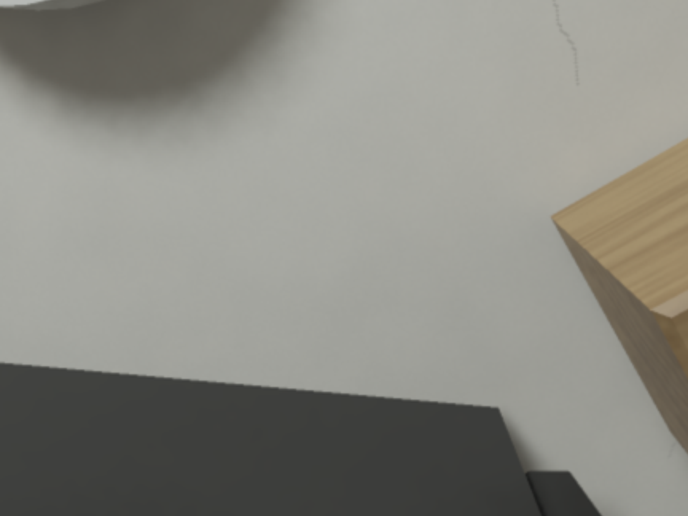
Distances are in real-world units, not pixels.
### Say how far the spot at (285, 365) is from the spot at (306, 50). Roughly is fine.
6 centimeters.

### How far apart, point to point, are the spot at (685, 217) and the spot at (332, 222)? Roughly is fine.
6 centimeters.

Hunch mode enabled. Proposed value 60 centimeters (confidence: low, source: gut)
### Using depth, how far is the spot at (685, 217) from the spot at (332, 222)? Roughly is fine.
6 centimeters.

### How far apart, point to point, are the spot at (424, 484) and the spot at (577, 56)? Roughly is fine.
8 centimeters.

